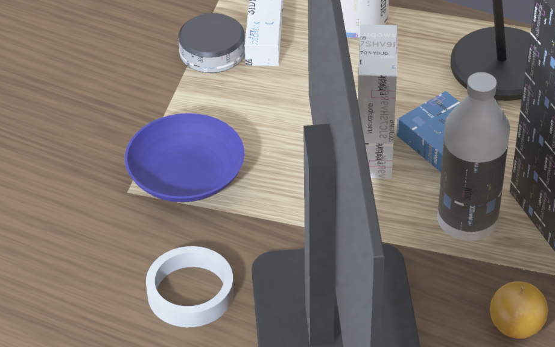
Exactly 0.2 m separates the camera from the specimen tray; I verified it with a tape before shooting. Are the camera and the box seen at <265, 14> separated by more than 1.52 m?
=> yes
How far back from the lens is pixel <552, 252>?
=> 1.66 m
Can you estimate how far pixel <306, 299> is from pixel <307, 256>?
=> 0.1 m
